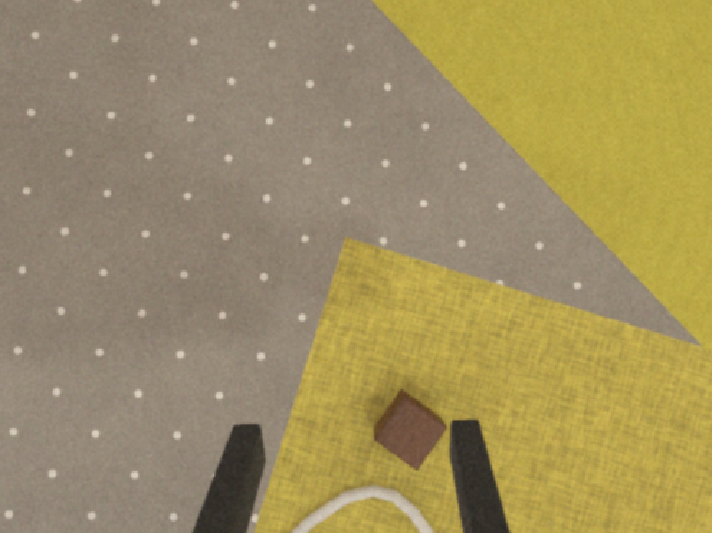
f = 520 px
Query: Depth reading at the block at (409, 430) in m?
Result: 0.255
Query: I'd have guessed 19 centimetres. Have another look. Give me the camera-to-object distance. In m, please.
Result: 0.255
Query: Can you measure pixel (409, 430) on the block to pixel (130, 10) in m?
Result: 0.272
